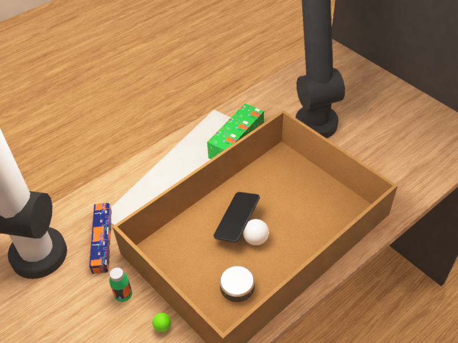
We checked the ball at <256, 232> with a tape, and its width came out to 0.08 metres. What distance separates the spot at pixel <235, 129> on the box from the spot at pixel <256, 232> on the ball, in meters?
0.48
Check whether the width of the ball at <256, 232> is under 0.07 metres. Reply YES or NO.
NO
